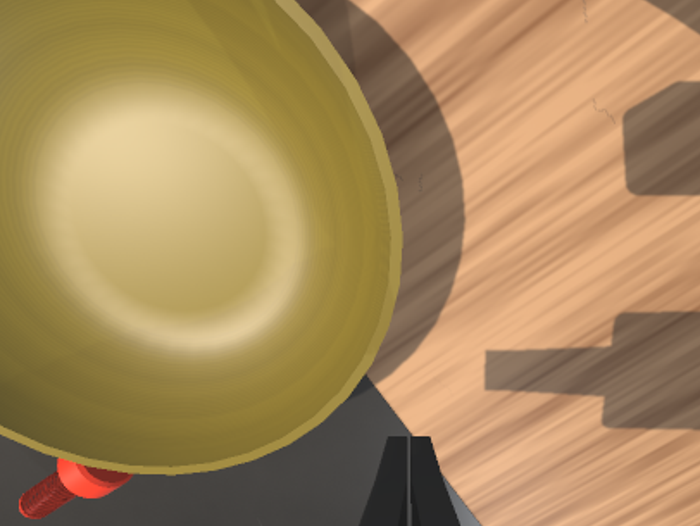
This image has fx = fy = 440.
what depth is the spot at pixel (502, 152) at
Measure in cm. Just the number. 13.8
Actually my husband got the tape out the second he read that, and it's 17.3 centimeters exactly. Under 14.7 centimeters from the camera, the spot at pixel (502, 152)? No
